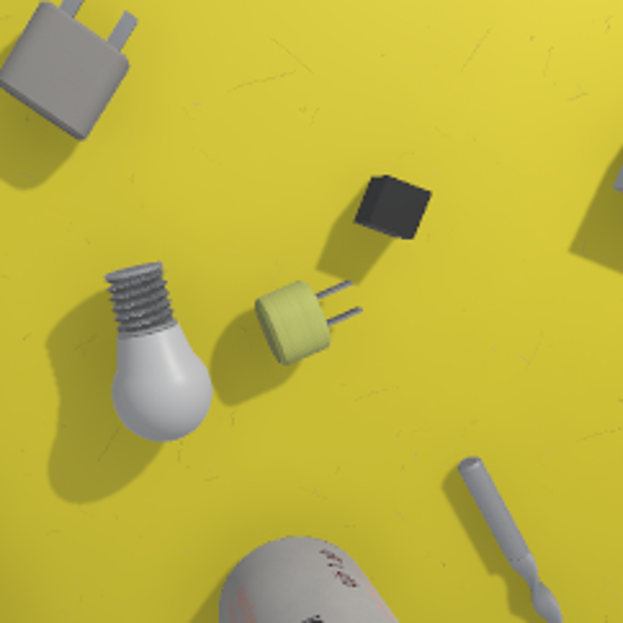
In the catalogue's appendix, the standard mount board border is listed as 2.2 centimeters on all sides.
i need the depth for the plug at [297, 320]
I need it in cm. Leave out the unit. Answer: 33.5
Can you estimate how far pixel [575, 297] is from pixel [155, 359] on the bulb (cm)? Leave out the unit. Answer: 19.9
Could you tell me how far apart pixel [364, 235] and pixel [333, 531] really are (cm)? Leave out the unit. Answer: 14
